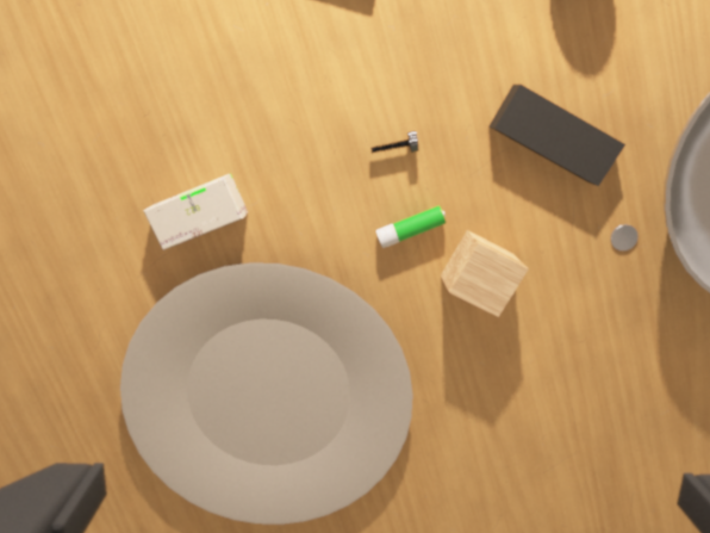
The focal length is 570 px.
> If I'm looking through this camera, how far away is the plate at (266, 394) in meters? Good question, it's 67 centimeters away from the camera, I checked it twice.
0.67 metres
